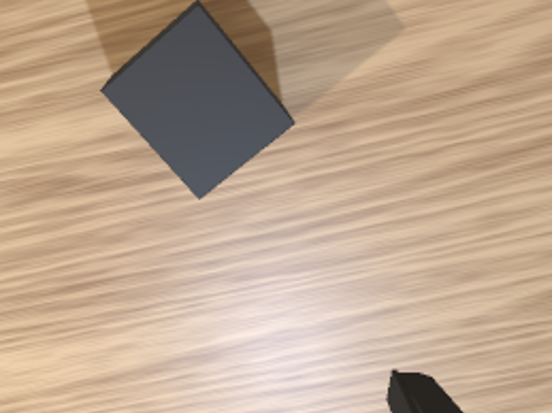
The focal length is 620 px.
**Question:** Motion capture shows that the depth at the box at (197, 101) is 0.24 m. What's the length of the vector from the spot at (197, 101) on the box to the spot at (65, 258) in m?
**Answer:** 0.115

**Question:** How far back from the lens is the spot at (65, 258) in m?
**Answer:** 0.298

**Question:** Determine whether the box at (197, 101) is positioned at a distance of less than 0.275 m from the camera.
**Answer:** Yep.

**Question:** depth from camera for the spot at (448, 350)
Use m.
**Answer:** 0.343

